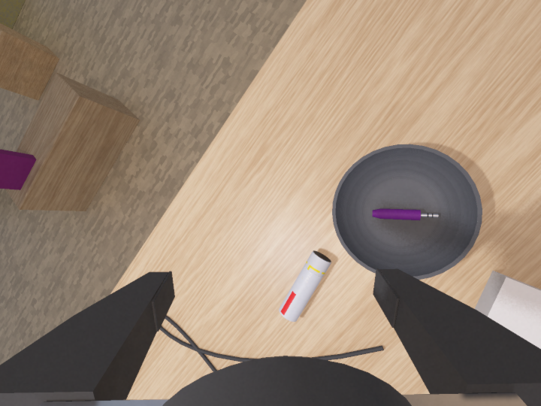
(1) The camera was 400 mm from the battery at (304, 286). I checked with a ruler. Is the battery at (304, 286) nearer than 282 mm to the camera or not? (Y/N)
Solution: N
